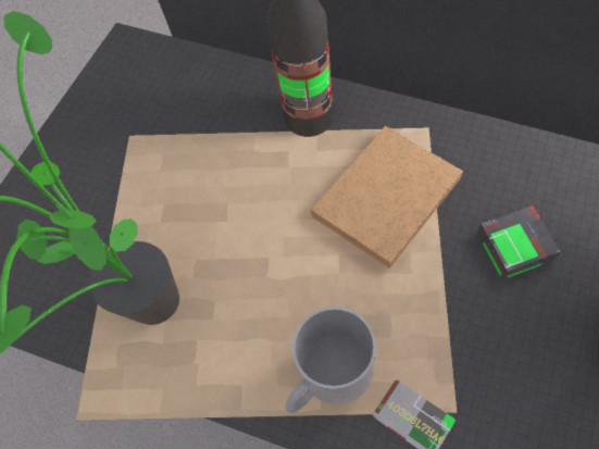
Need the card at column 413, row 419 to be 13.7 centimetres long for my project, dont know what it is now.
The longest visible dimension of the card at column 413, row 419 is 8.4 centimetres.
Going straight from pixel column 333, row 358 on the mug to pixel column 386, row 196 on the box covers 23.8 centimetres.
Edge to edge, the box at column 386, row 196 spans 13.9 centimetres.
